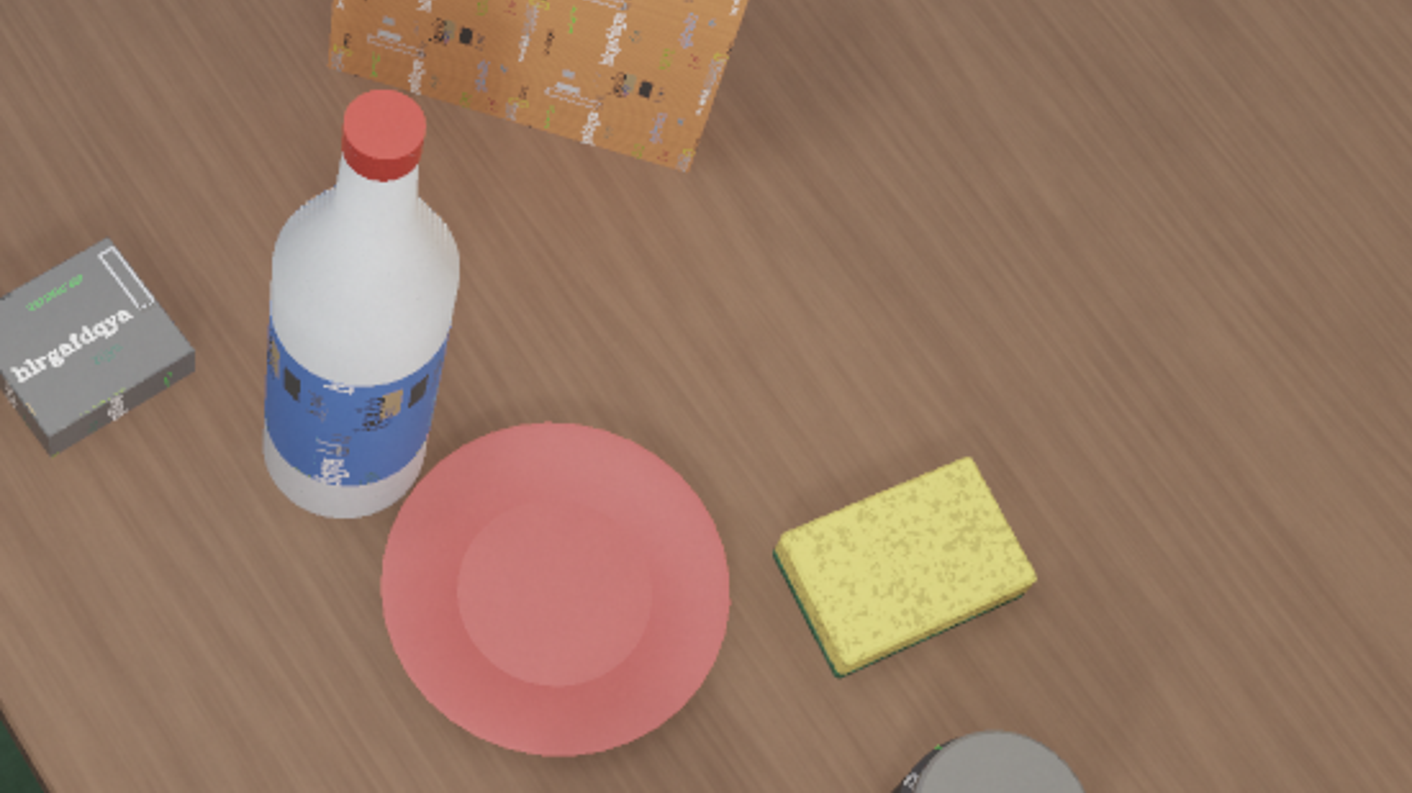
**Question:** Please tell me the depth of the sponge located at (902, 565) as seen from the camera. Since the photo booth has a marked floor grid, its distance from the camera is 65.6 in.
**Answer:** 65.6 in

